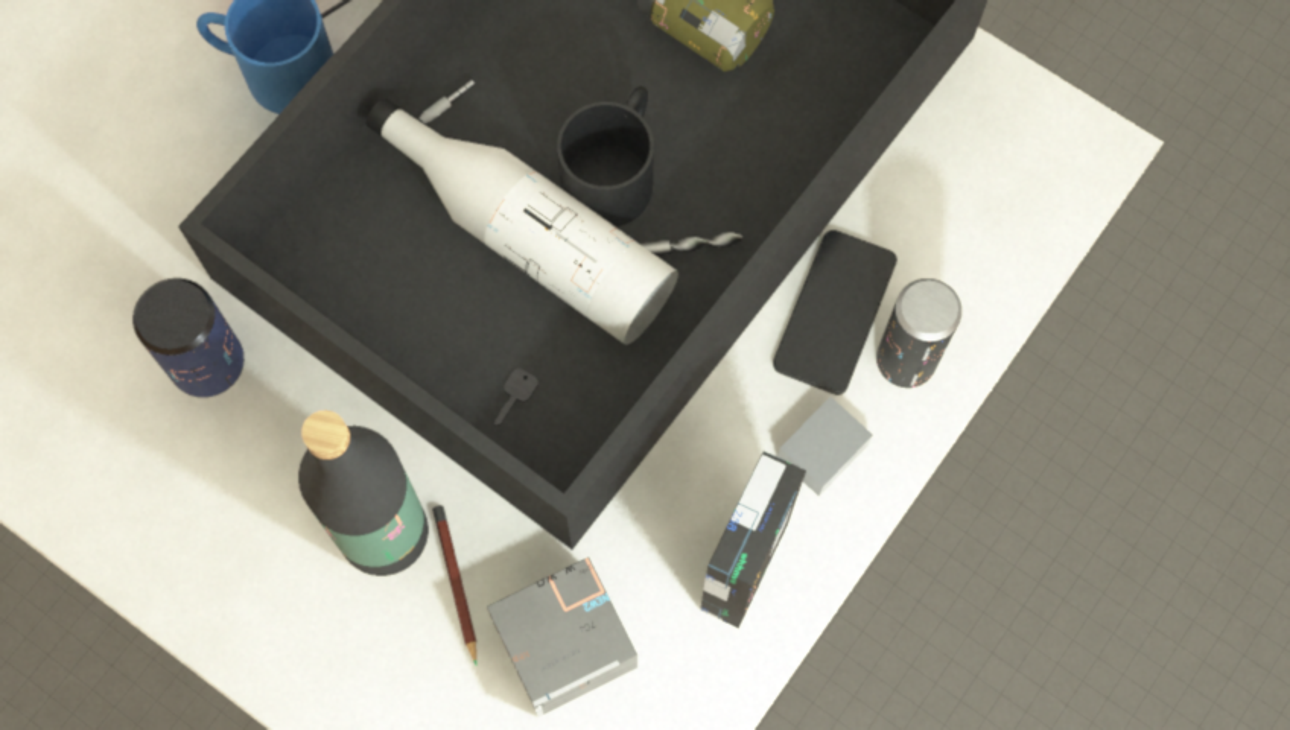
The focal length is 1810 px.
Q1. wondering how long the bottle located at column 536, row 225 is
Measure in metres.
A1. 0.31m

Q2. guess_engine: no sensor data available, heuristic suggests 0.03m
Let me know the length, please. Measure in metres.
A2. 0.31m

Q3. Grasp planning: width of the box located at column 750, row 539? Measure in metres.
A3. 0.04m

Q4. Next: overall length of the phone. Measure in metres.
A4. 0.14m

